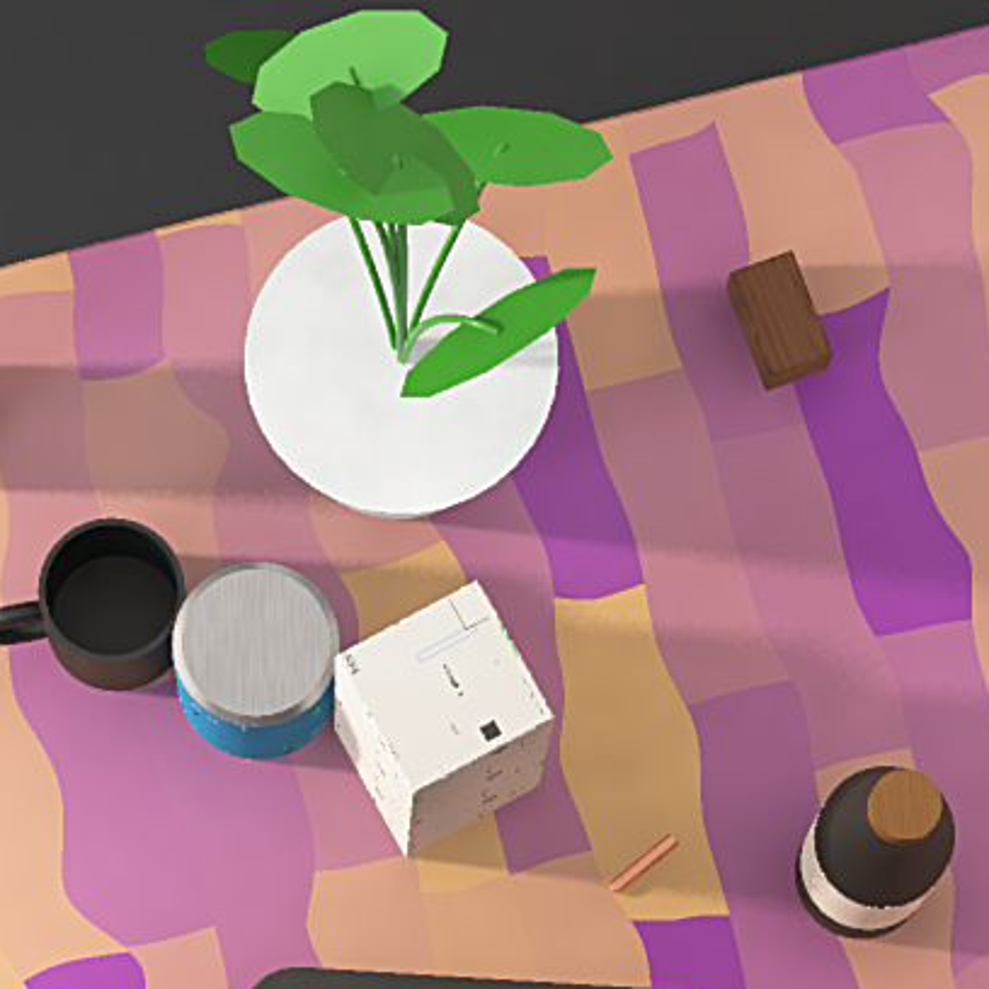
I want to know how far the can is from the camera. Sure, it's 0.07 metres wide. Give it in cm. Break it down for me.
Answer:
True size = 7.0 cm (as stated)
Edges: (175, 661), (335, 661)
Apparent size = 335 - 175 = 160 px
Focal length ≈ 6360 px
Distance = focal length * true size / apparent size = 6360 * 7.0 / 160 = 278.2 cm
